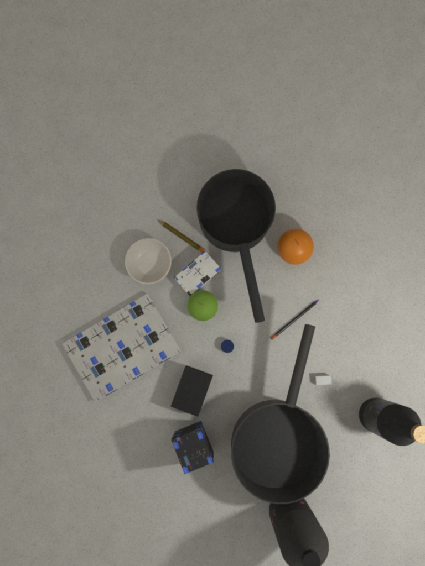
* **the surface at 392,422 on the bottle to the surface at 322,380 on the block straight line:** 22 centimetres
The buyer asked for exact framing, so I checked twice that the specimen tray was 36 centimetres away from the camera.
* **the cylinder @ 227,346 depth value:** 133 centimetres
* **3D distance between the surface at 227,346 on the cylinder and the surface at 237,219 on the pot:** 29 centimetres
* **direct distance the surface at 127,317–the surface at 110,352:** 9 centimetres
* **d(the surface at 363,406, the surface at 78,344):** 65 centimetres
